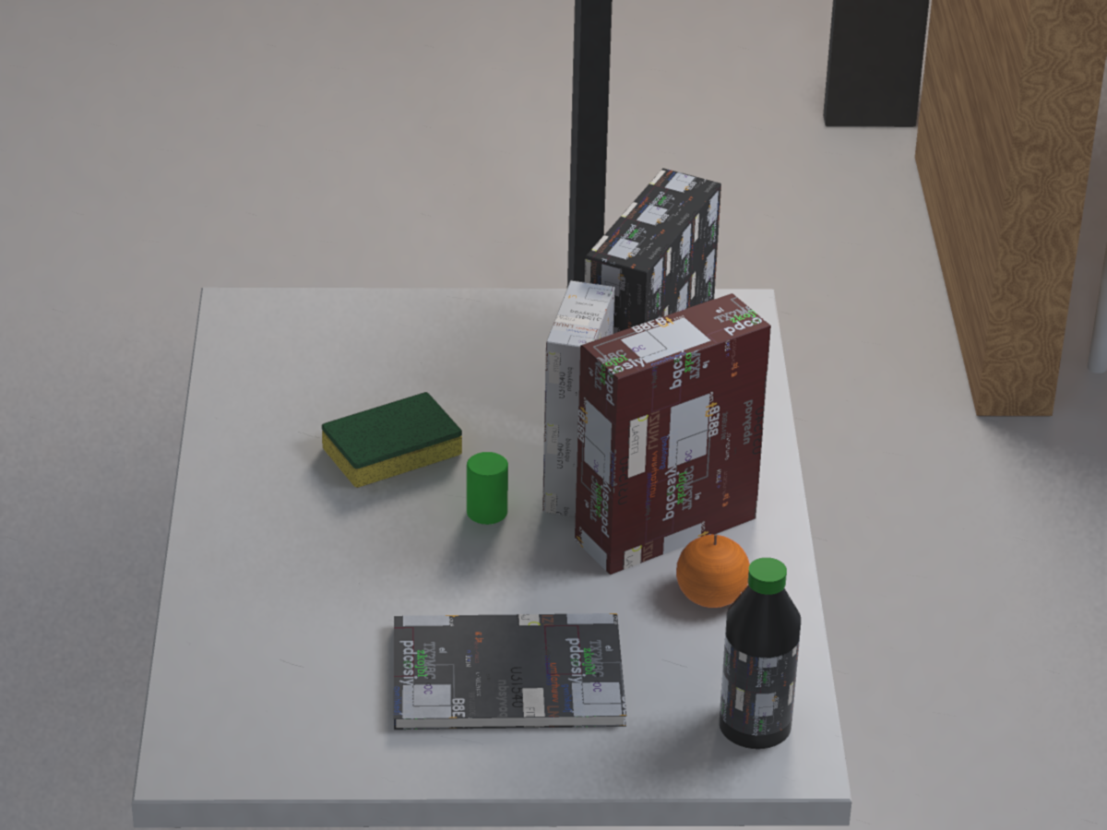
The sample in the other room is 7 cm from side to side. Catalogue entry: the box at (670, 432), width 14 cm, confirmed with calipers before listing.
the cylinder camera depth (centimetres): 210
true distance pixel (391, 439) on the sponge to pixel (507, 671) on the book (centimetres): 26
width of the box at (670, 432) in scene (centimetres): 14
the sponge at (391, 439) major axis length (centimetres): 10
